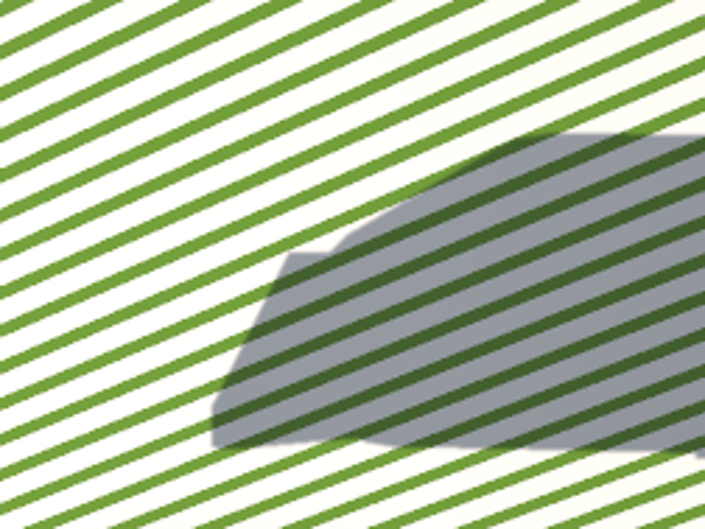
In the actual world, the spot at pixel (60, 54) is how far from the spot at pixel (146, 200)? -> 0.037 metres.
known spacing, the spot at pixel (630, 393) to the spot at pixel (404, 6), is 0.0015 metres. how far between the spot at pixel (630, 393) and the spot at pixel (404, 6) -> Roughly 0.102 metres. The 0.0015 metres figure must have the wrong number or unit.
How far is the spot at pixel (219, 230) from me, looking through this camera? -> 0.196 metres.
